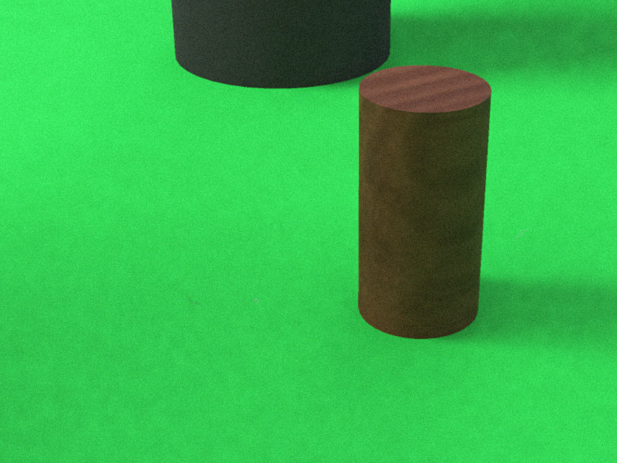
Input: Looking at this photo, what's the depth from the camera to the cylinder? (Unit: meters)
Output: 0.26
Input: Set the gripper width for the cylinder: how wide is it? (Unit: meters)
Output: 0.03
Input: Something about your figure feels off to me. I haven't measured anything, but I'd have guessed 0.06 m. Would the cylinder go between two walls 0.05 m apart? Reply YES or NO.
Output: YES
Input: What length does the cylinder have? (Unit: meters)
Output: 0.07
